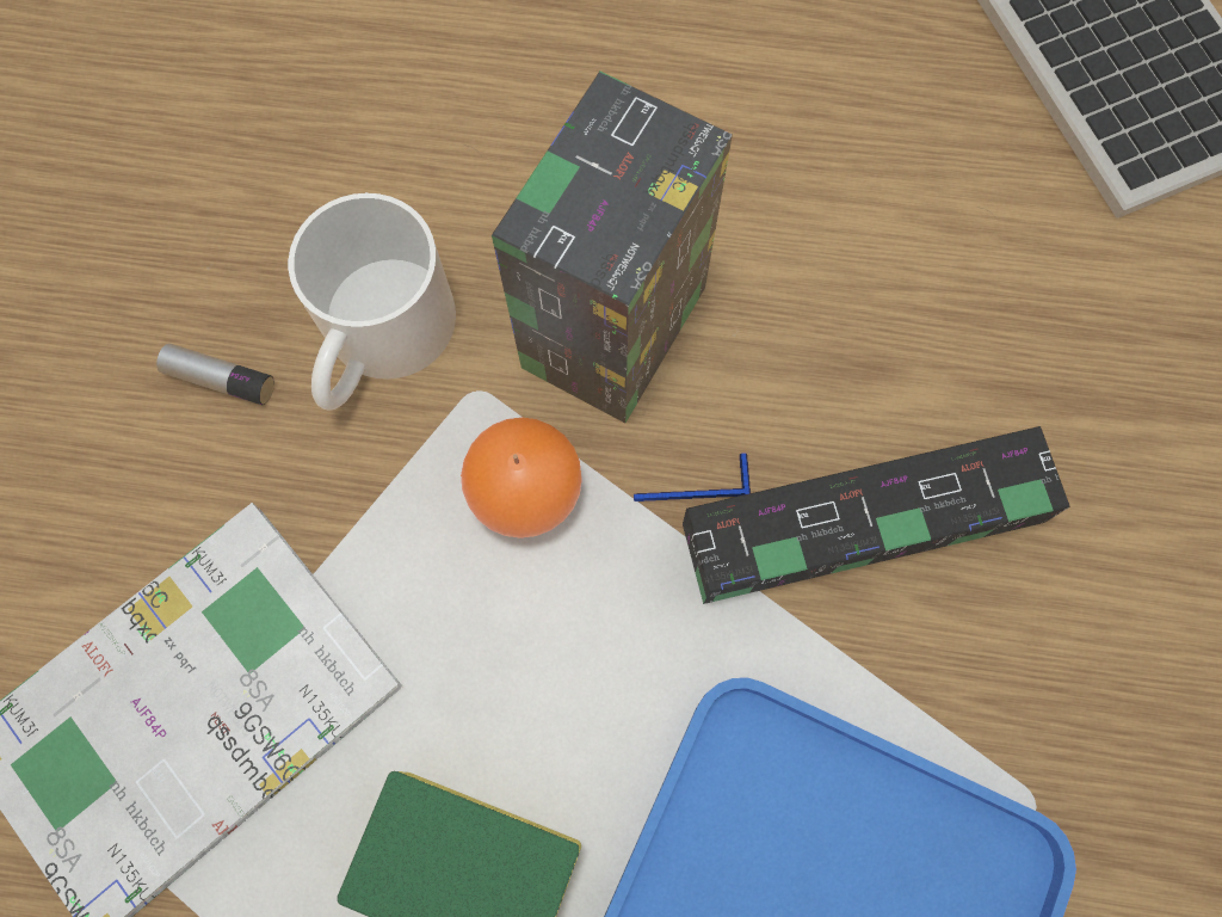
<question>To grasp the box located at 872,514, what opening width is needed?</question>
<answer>2 inches.</answer>
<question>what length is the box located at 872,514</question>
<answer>8 inches.</answer>
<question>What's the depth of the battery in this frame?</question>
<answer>24.9 inches.</answer>
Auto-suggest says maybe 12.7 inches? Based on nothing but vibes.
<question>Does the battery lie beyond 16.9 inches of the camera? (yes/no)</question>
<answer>Yes.</answer>
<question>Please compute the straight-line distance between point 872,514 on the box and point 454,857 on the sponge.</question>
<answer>10.9 inches.</answer>
